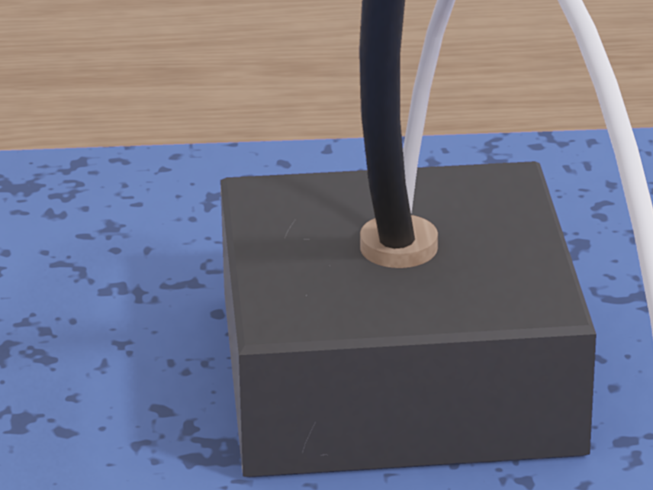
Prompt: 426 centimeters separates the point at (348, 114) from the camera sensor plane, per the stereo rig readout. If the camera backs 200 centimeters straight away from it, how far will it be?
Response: 626 centimeters

